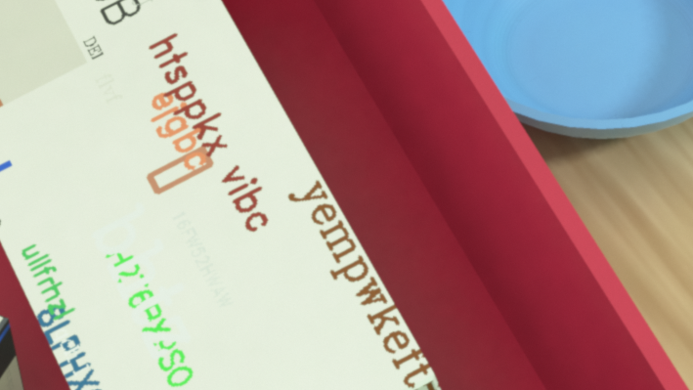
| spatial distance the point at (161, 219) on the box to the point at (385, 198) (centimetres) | 11 |
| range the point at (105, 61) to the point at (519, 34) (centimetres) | 14.3 |
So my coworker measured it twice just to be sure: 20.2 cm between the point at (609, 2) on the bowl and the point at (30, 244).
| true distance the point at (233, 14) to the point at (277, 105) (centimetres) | 13.5 |
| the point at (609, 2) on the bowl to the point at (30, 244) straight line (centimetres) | 20.2 |
